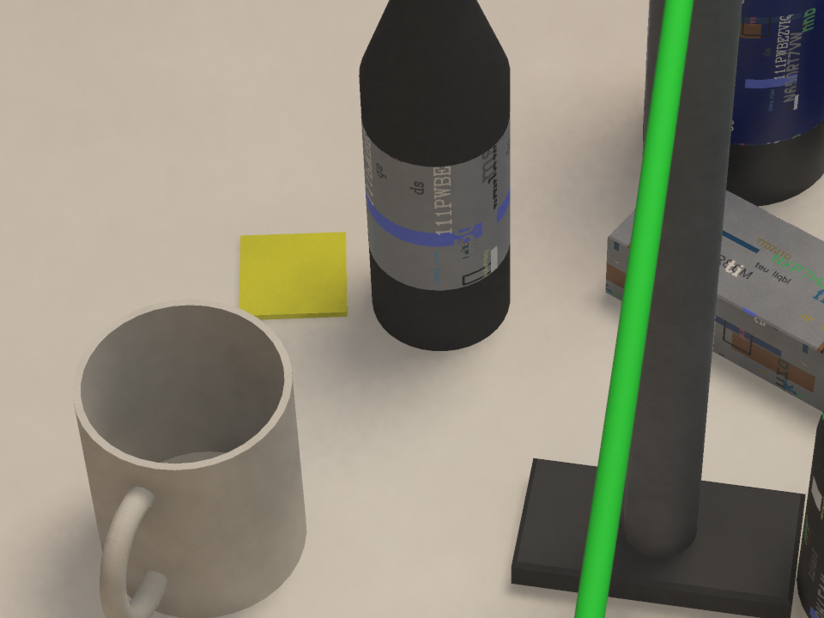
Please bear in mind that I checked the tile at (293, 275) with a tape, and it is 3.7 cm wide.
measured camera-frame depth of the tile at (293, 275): 98.1 cm
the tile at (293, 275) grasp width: 3.7 cm
